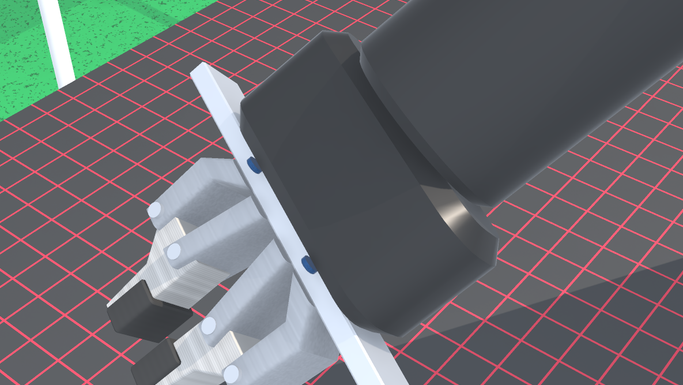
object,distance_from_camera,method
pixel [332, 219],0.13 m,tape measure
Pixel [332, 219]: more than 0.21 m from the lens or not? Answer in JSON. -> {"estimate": false}
